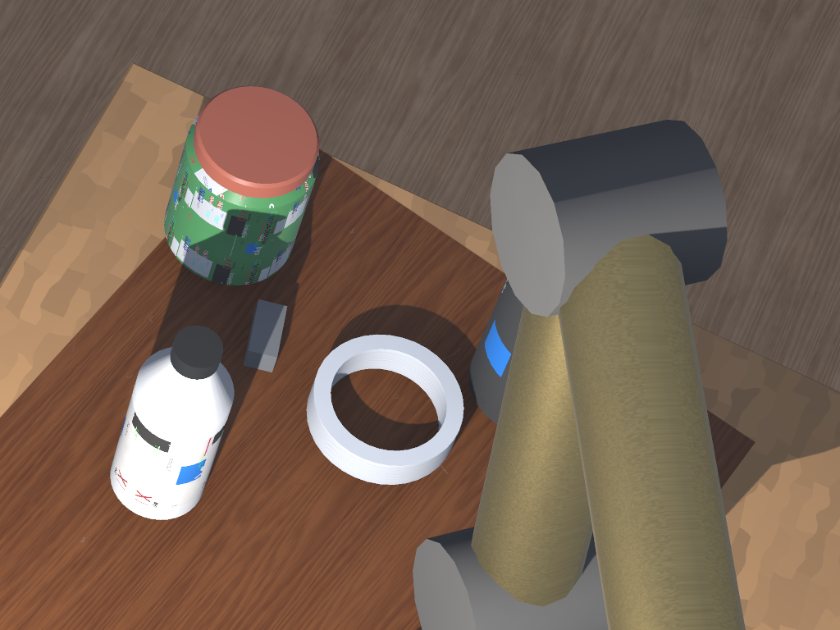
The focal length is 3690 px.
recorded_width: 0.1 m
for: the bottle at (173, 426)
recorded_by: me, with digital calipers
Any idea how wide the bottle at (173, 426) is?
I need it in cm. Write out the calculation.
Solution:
Physical size ≈ 10.0 cm (from the question)
Answer: 10.0 cm
